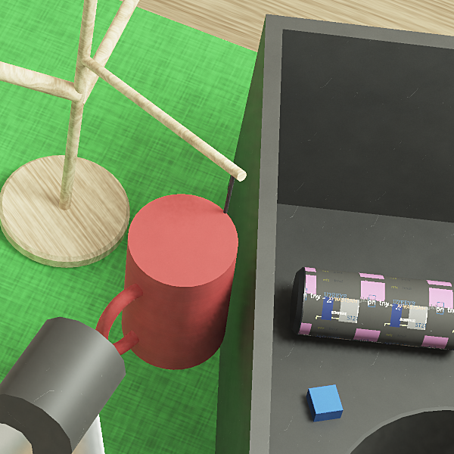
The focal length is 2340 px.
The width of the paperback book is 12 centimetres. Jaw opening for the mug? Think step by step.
Distance from the camera ~ 163.1 cm
Edge pixels: (125, 264), (230, 299)
Size in pixels = sqrt((230 - 125)**2 + (299 - 264)**2) = 111 px
Real size = distance from the camera * size in pixels / focal length = 163.1 * 111 / 2340 = 7.7 cm
